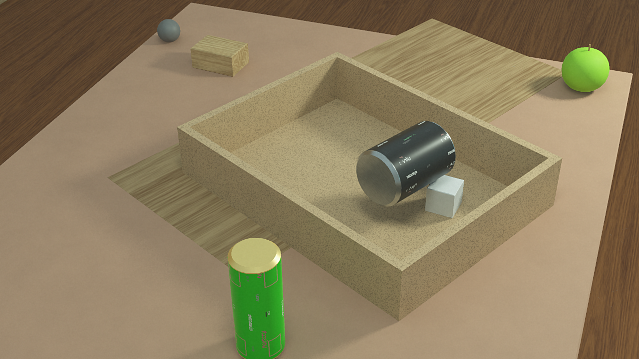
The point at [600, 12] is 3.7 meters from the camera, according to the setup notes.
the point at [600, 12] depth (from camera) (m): 3.7
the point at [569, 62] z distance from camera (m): 1.54
